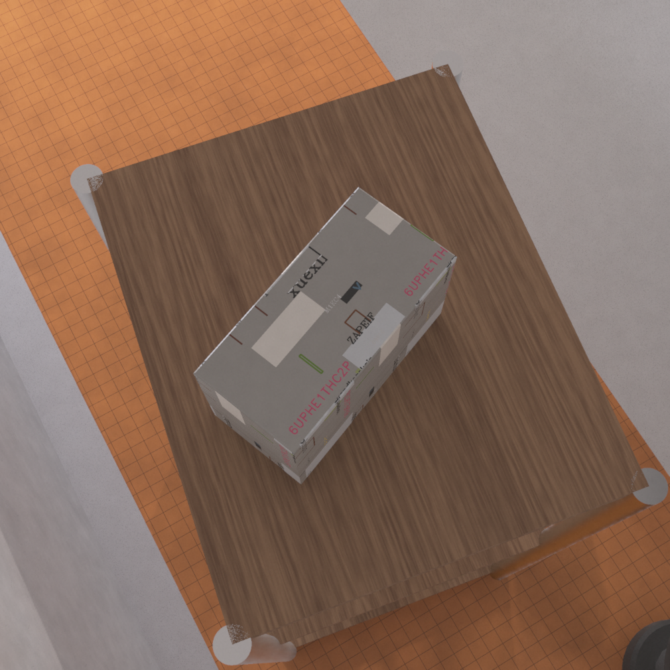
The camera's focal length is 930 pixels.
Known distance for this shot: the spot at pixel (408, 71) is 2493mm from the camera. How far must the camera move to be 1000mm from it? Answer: 1493mm
